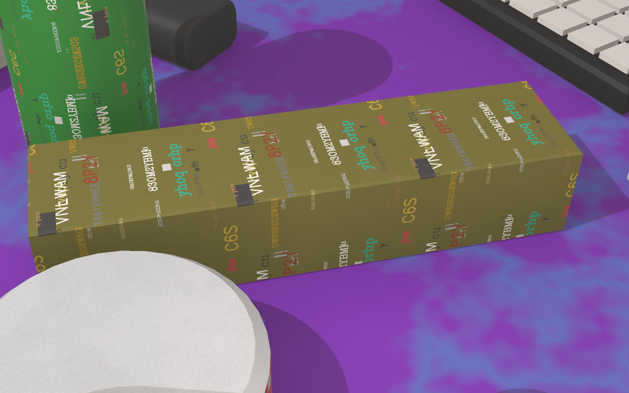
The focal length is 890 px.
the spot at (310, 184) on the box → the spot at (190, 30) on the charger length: 0.134 m.
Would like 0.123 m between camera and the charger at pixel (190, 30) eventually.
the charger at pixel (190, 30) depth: 0.39 m.
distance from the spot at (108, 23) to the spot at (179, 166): 0.057 m.
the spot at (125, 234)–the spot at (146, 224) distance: 0.007 m.
